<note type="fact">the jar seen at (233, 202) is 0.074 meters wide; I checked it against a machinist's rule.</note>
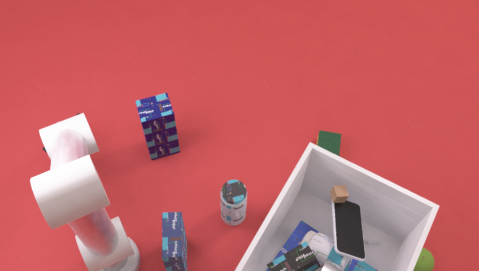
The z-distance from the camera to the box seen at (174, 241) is 1.419 meters.
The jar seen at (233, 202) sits 1.522 meters from the camera.
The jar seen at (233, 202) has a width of 0.074 meters.
